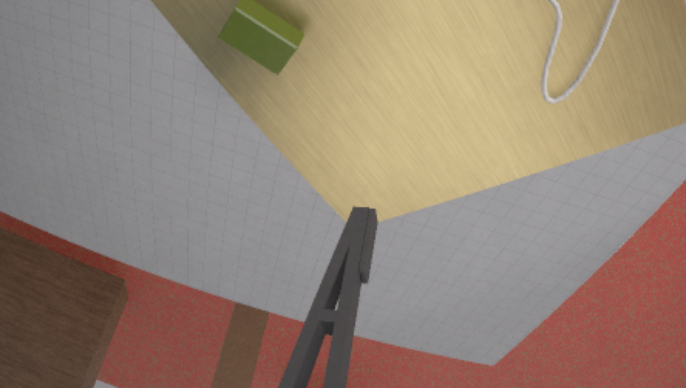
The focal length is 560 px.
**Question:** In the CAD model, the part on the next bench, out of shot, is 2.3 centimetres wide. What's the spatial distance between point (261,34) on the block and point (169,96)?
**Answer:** The straight-line distance between point (261,34) on the block and point (169,96) is 14.4 centimetres.

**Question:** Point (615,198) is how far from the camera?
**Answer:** The range from the camera to point (615,198) is 49.1 centimetres.

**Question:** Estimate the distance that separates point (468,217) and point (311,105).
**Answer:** A string stretched from point (468,217) to point (311,105) would measure 19.6 centimetres.

